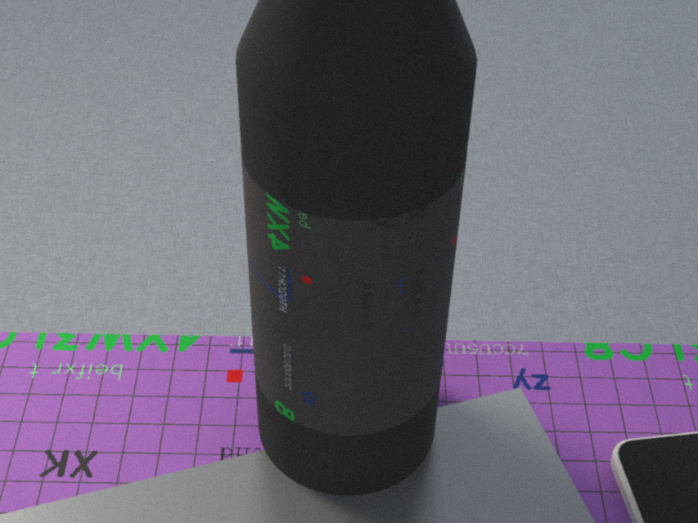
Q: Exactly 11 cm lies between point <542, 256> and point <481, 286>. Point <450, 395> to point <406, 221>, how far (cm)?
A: I get 13 cm.
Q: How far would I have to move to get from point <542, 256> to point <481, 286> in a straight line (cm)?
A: It comes to 11 cm.
